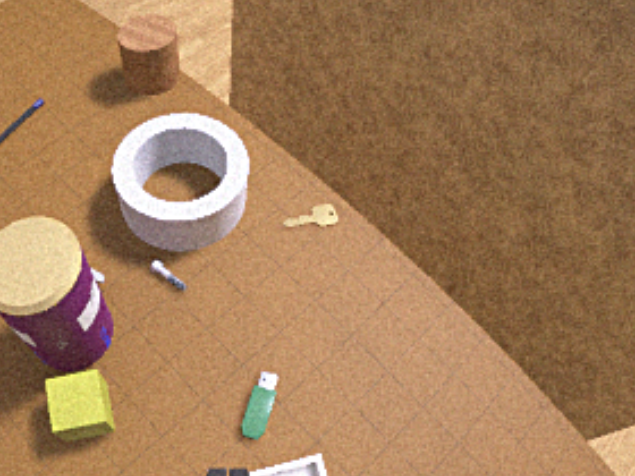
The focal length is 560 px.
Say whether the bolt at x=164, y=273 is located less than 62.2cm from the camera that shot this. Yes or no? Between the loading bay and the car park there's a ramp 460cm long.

Yes.

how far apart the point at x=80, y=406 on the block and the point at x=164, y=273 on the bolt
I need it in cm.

13cm.

